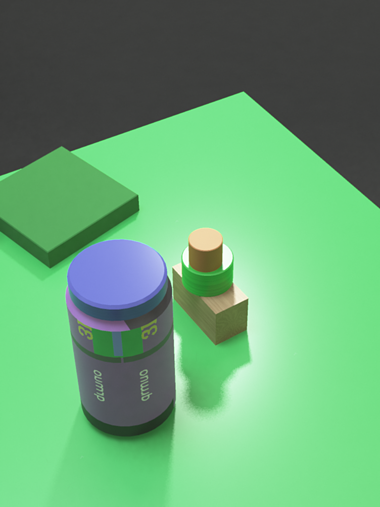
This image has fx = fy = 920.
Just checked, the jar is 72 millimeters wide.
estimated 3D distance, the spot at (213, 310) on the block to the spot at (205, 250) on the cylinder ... 54 millimeters.
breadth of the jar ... 72 millimeters.
